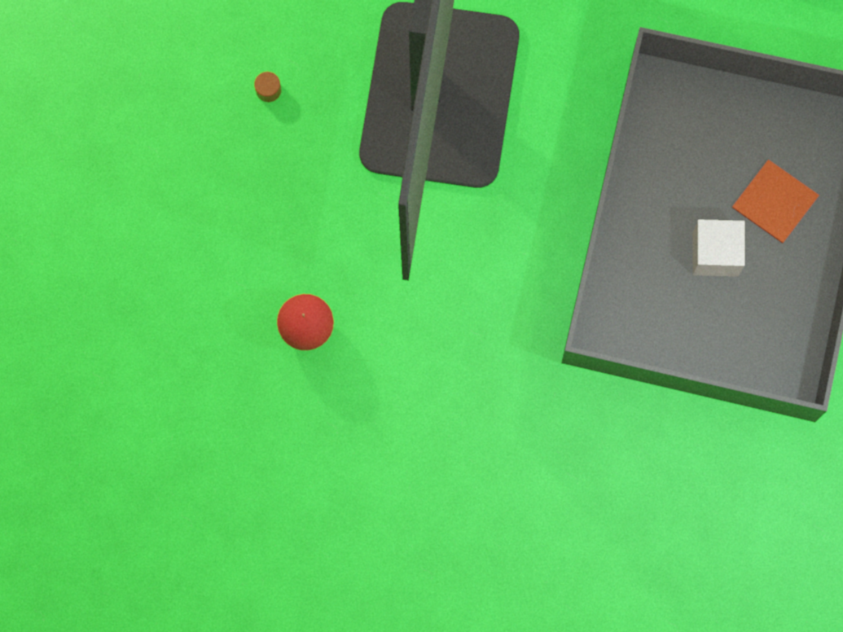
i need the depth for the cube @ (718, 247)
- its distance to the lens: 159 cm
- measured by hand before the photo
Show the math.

Distance = 159.0 cm, as given
So the depth is 159.0 cm.
